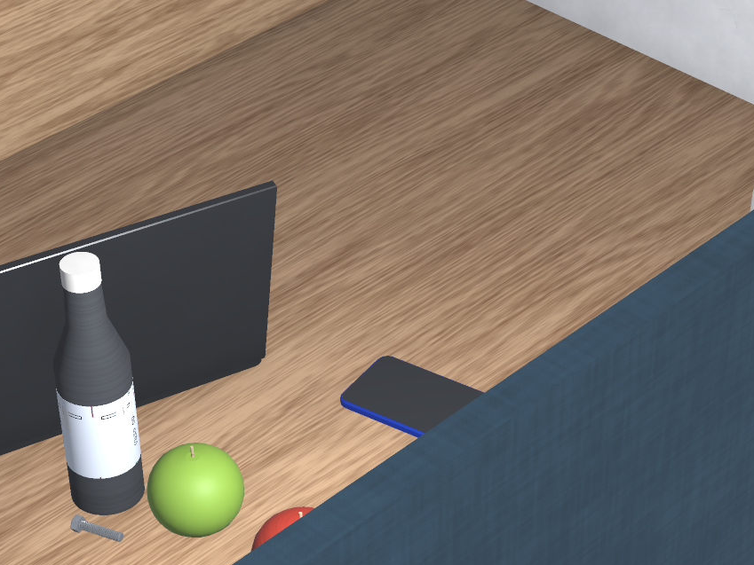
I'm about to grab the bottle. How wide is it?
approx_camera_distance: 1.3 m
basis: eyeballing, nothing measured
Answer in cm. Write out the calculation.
Distance from the camera ≈ 167.2 cm
Edge pixels: (56, 388), (131, 378)
Apparent span = √((131 - 56)² + (388 - 378)²) = 76 px
Focal length ≈ 2140 px
True span = distance from the camera · apparent span / focal length = 167.2 · 76 / 2140 = 5.9 cm
